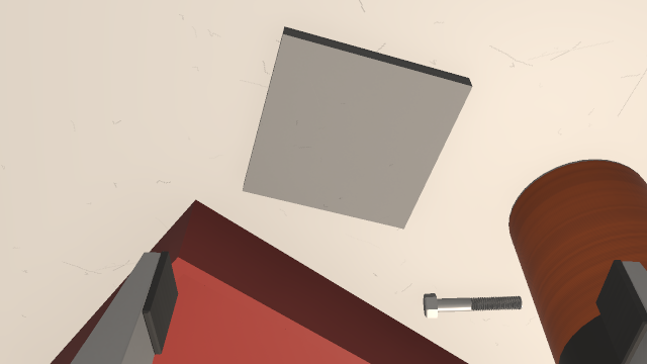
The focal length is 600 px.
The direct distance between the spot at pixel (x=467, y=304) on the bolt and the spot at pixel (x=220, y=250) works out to 0.11 metres.
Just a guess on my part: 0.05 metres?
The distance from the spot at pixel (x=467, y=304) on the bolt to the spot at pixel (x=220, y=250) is 0.11 metres.
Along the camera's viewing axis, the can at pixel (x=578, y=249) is 0.19 metres out.
